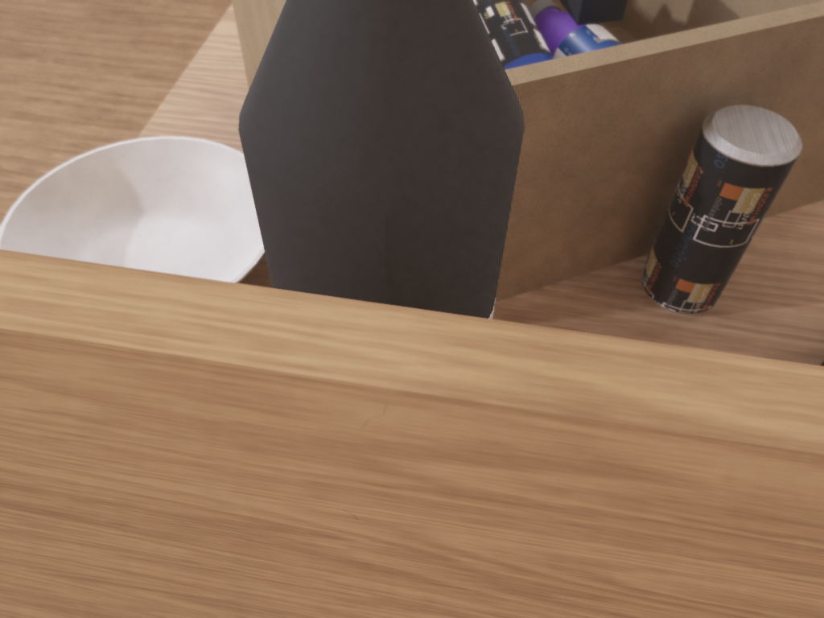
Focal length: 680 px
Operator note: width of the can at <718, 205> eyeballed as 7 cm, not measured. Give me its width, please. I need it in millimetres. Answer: roughly 52 mm
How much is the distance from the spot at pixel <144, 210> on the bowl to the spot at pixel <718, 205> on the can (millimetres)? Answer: roughly 397 mm
